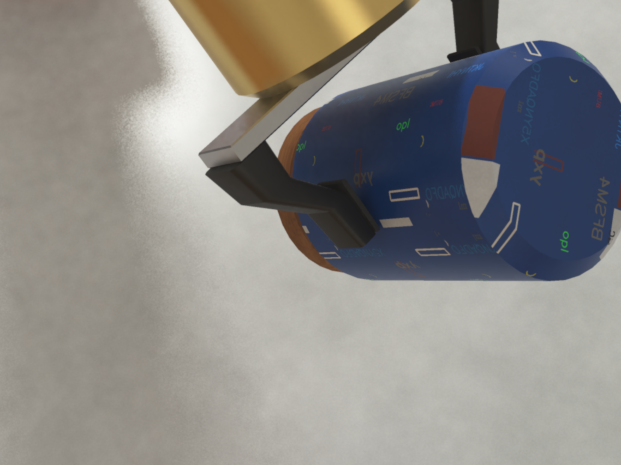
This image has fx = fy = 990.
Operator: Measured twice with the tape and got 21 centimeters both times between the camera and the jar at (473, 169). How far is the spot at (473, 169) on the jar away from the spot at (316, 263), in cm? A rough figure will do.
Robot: Approximately 9 centimeters.
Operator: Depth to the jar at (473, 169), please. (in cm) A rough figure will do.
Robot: 21 centimeters.
